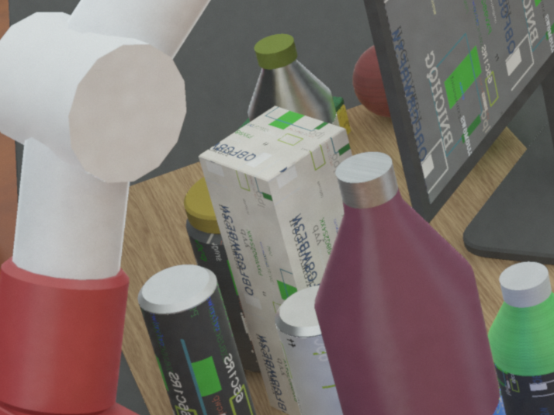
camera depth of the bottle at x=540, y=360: 132.3 centimetres
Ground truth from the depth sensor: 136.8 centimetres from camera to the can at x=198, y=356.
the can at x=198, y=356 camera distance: 136.8 centimetres
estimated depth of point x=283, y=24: 195.9 centimetres
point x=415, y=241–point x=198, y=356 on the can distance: 30.2 centimetres
